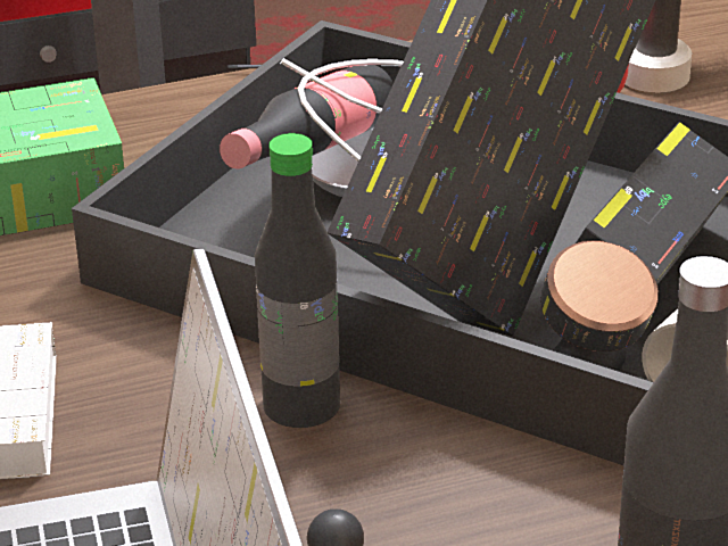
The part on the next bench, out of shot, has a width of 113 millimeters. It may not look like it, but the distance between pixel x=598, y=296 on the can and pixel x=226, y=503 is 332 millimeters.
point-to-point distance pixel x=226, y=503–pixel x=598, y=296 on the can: 332 millimeters
